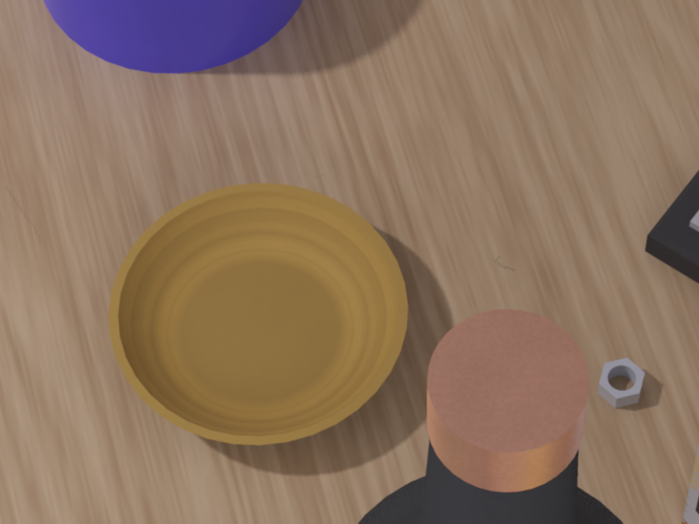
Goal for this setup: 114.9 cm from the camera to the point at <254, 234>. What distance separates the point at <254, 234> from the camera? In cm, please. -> approx. 85.1 cm
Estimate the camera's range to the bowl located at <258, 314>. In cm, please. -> approx. 84 cm
